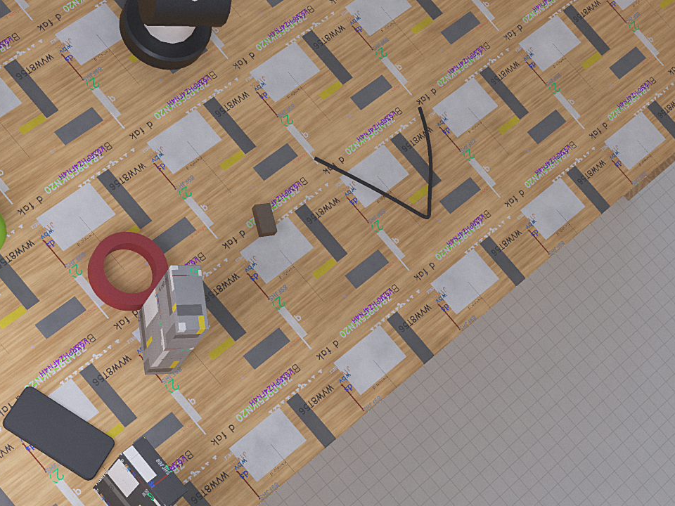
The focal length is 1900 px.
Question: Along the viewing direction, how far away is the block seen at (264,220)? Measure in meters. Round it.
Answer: ~2.8 metres.

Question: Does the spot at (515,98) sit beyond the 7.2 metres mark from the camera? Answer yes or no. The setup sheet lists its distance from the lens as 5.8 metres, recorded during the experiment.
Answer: No.

